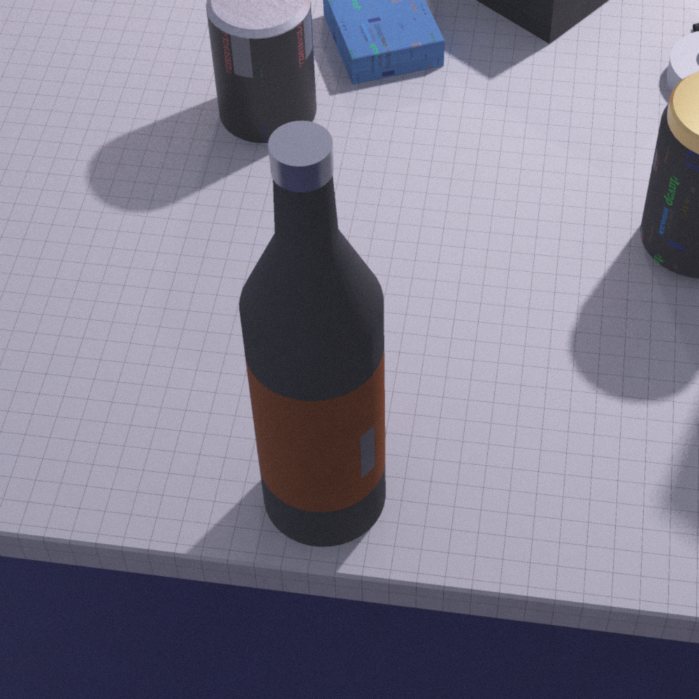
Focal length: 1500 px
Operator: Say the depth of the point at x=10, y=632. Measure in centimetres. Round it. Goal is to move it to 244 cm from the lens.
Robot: 184
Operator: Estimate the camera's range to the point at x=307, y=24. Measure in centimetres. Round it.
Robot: 106
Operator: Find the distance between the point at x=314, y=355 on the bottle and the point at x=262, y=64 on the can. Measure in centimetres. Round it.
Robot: 36
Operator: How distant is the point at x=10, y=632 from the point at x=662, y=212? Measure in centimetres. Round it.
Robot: 113
